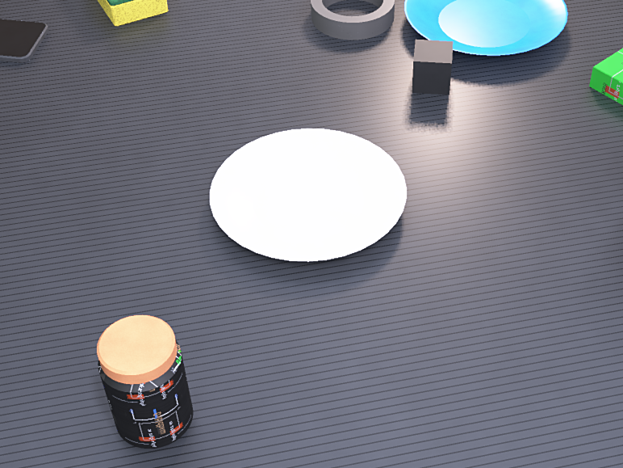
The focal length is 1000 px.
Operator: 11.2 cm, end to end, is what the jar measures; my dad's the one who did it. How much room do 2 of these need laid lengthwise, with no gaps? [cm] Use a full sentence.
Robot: It works out to 22.4cm.
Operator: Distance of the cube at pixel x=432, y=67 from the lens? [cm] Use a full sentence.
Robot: Along the camera's viewing axis, the cube at pixel x=432, y=67 is 113.1cm out.
